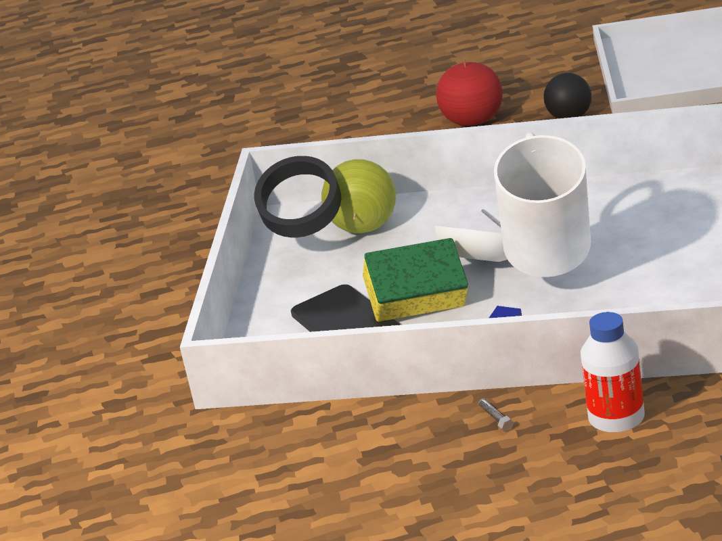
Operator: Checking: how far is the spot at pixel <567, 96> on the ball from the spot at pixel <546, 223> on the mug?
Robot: 1.4 feet
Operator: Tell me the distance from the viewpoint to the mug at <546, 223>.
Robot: 6.1 feet
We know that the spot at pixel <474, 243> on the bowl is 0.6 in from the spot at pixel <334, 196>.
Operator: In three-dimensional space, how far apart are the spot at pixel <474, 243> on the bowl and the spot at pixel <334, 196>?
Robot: 0.6 in can't be right. It looks like about 0.6 feet.
